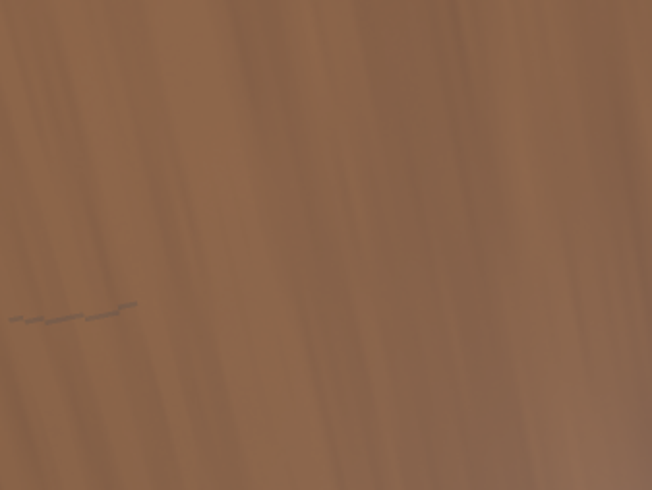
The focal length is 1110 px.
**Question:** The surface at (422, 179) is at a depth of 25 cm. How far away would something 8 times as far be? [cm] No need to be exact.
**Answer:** 200

